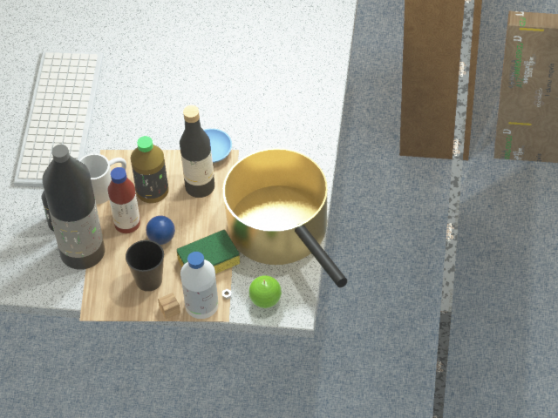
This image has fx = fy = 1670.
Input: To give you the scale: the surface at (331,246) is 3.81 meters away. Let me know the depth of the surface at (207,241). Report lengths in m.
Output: About 2.9 meters.
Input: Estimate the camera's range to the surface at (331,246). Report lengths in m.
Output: 3.81 meters.
